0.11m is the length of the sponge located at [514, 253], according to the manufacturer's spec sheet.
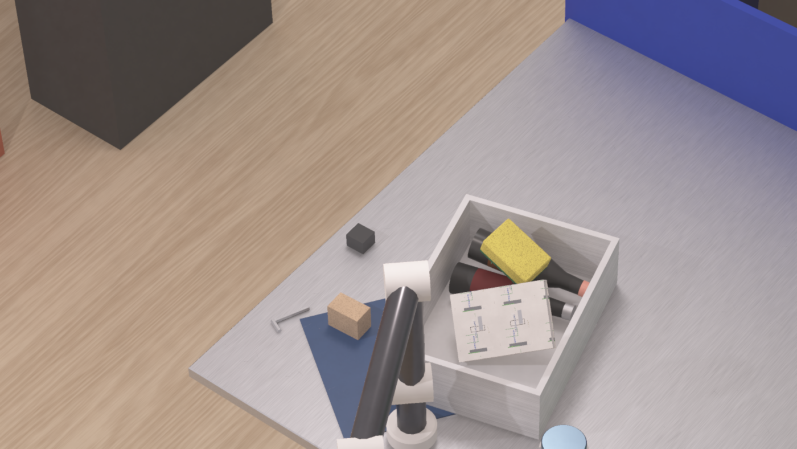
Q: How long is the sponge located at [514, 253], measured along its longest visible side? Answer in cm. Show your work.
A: Physical span ≈ 11.0 cm (given)
No estimate is needed, so the answer is 11.0 cm.
